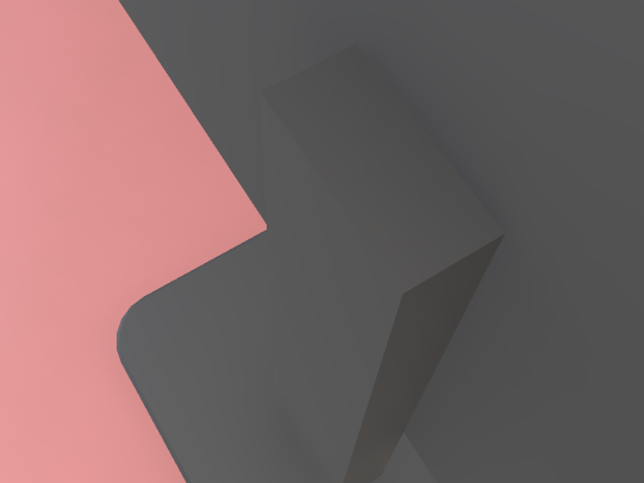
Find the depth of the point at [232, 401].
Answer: 44.4 centimeters or so.
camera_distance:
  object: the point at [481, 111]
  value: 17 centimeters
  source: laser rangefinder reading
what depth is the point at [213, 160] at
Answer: Depth: 50.2 centimeters.
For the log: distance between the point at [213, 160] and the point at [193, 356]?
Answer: I get 11.6 centimeters.
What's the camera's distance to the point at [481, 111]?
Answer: Using the given value, 17 centimeters.
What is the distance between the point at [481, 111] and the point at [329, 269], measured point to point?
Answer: I get 6.4 centimeters.
